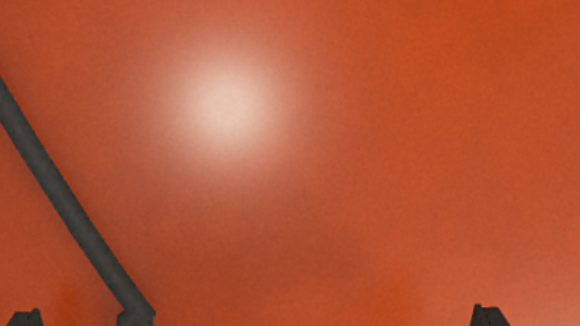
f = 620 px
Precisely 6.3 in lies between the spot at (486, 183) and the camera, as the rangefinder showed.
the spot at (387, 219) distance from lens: 6.2 in
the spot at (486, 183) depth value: 6.3 in
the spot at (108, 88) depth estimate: 5.8 in
